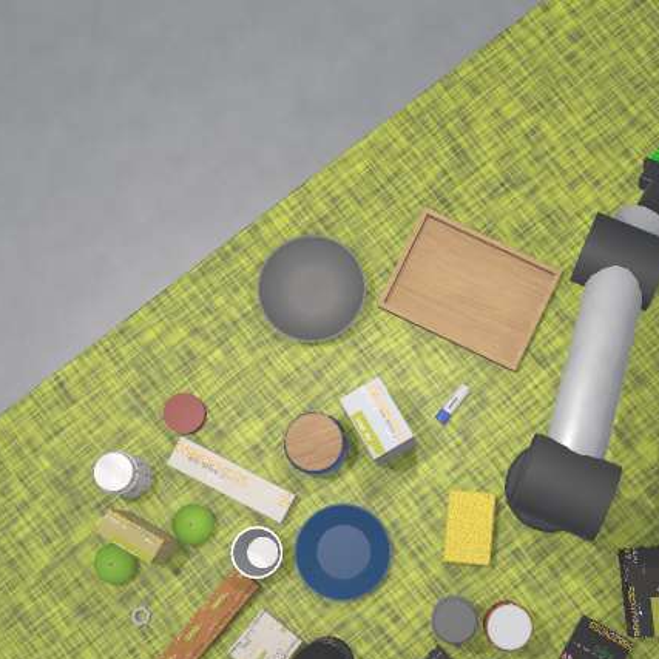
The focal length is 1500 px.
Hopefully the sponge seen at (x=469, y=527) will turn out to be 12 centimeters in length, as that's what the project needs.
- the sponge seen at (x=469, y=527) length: 10 centimeters
